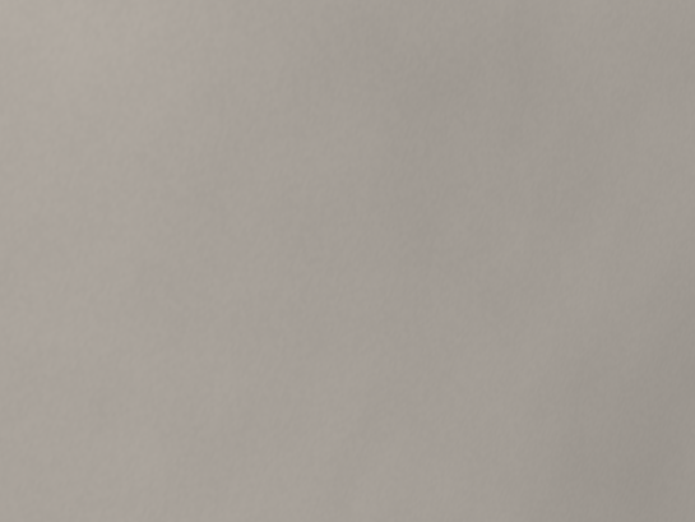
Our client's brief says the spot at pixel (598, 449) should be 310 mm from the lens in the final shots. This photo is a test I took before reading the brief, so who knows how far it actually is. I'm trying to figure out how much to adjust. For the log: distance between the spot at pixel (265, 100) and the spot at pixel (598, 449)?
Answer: 85 mm
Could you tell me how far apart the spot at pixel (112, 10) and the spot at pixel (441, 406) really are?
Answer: 77 mm
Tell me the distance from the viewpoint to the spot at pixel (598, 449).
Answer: 344 mm
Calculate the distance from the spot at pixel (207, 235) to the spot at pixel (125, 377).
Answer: 16 mm
